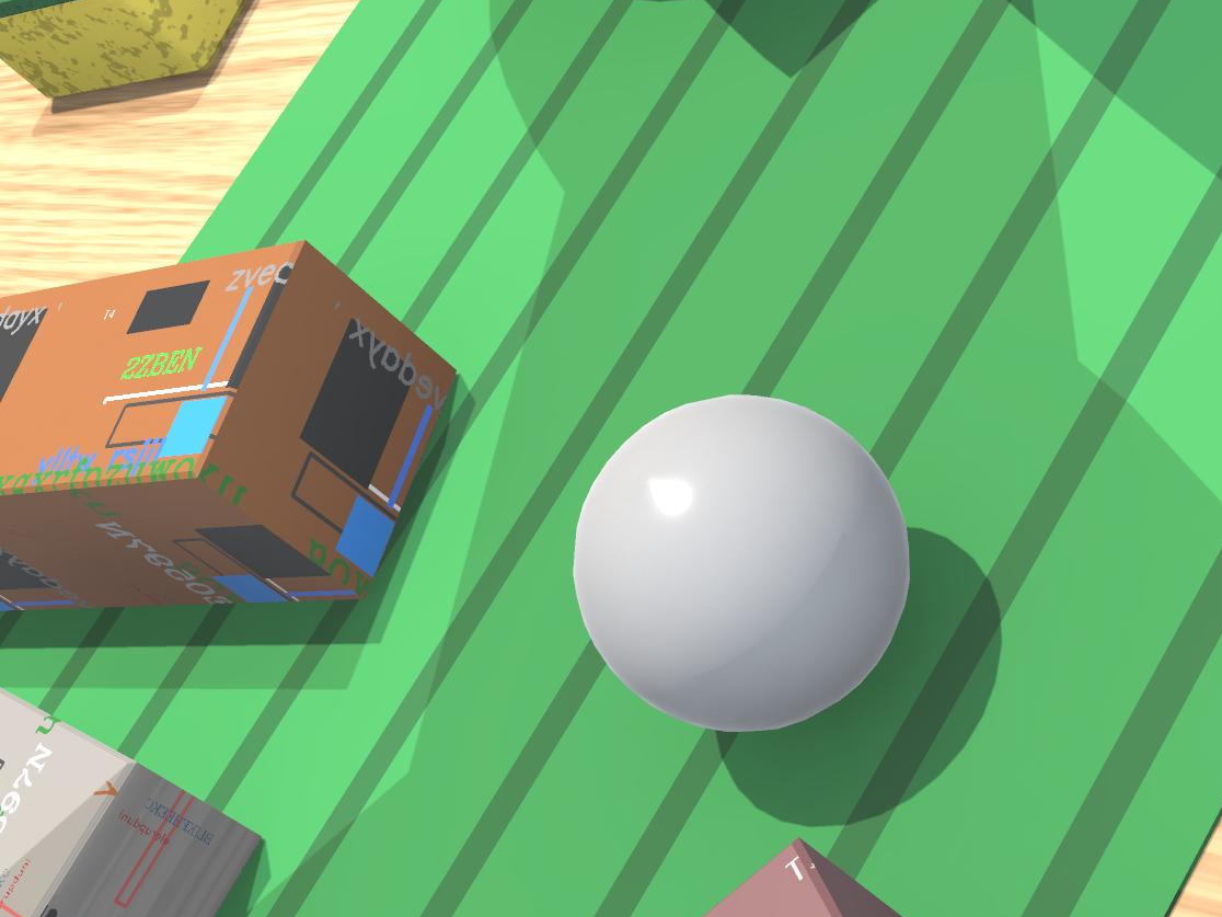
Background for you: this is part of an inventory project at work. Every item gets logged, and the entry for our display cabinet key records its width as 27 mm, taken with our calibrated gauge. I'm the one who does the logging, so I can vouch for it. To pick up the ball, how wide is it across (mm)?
41 mm
